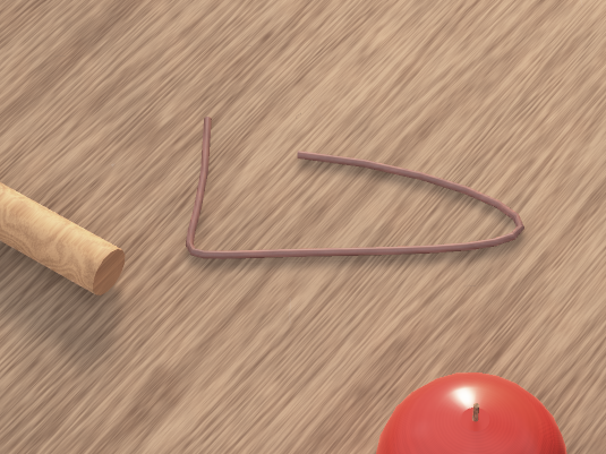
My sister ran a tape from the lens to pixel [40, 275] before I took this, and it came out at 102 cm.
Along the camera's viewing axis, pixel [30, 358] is 98.9 cm out.
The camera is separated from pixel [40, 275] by 102 cm.
